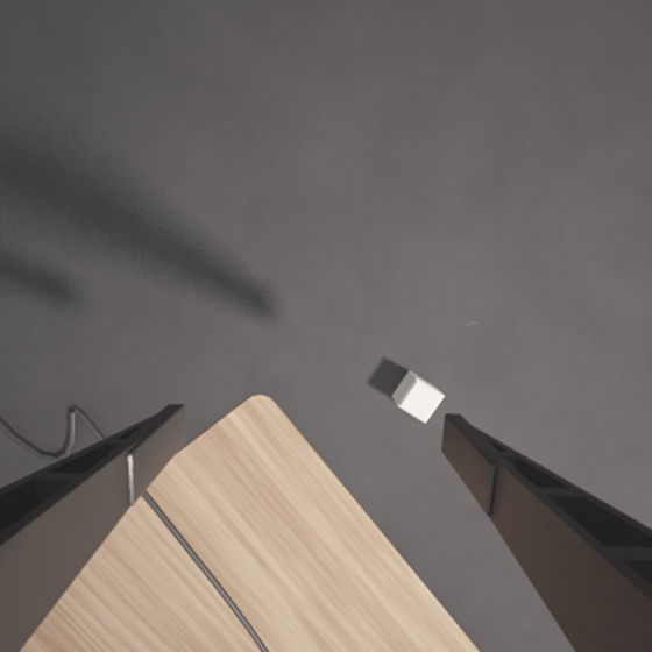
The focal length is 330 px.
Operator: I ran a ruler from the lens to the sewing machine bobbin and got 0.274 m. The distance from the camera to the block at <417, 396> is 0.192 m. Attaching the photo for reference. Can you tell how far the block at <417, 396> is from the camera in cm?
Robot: 19.2
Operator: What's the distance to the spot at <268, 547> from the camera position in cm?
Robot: 22.6
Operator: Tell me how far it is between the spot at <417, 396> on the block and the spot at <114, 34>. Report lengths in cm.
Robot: 27.4
